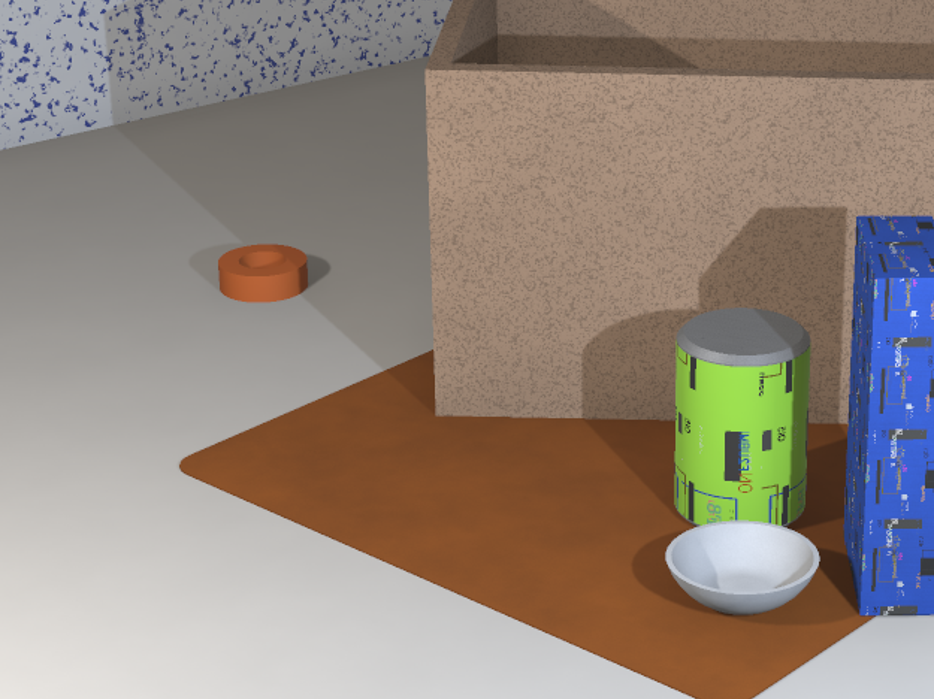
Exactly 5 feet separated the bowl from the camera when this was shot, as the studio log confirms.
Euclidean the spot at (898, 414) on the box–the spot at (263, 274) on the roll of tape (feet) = 2
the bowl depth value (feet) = 5
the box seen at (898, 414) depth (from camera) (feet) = 5
